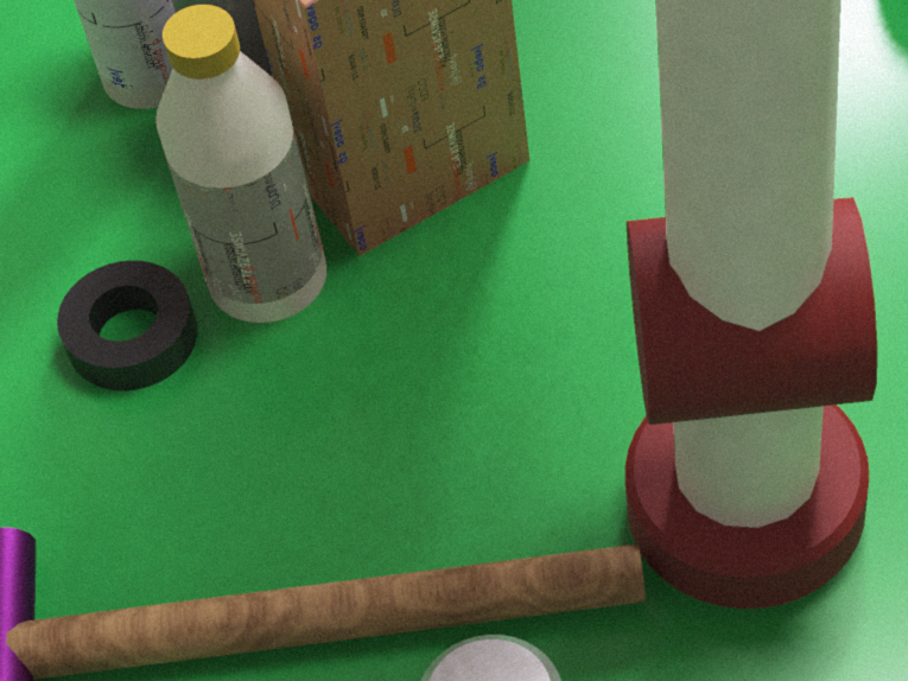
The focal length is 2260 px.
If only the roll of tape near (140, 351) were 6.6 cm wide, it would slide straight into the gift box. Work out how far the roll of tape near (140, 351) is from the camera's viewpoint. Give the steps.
True size: about 6.1 cm
Edge pixels: (65, 350), (189, 301)
Size in the image = sqrt((189 - 65)^2 + (350 - 301)^2) = 133 px
Distance = focal length * true size / size in the image = 2260 * 6.1 / 133 = 103.7 cm
